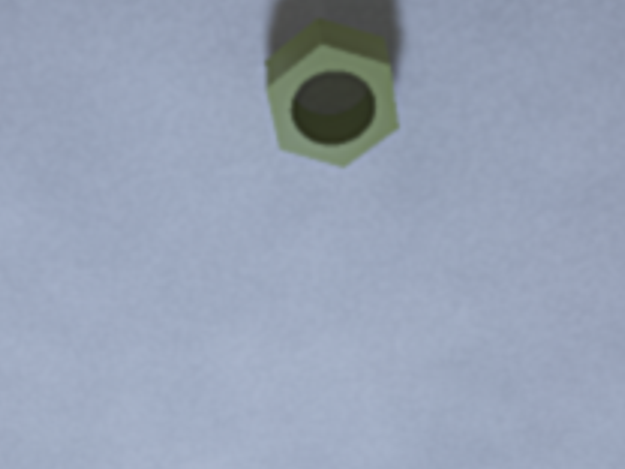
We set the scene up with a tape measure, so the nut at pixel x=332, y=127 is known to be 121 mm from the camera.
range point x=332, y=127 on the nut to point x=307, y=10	13 mm
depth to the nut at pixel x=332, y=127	121 mm
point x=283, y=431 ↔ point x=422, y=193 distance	42 mm
